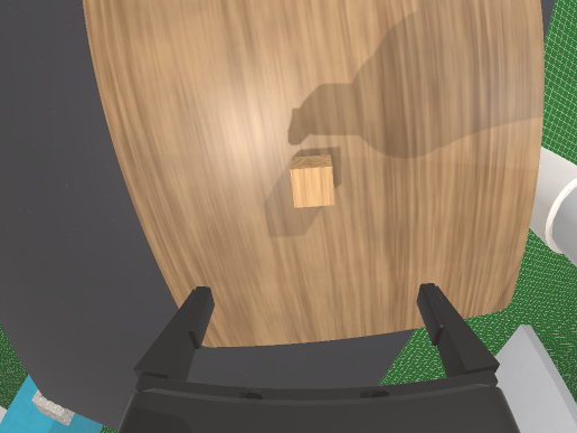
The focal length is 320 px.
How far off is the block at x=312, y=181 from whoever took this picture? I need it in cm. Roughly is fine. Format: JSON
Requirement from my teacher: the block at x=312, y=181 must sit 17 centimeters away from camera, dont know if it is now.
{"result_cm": 22}

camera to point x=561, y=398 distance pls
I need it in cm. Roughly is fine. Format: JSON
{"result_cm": 86}

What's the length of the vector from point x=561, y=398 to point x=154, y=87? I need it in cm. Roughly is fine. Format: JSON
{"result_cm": 165}

